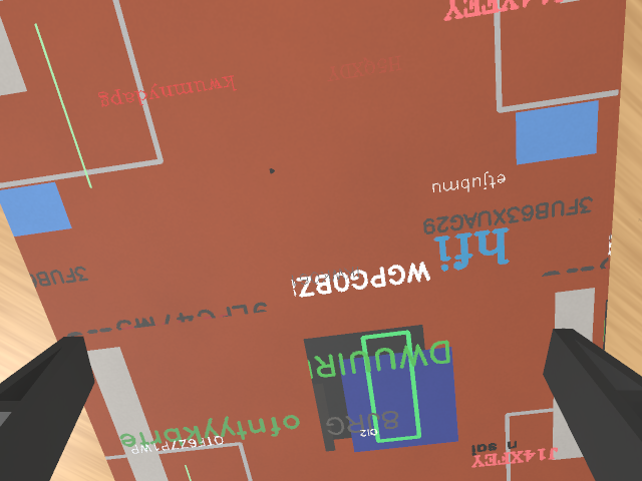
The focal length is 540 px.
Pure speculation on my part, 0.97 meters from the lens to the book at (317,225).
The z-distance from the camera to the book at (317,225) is 0.137 meters.
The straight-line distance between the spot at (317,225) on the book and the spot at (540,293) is 0.062 meters.
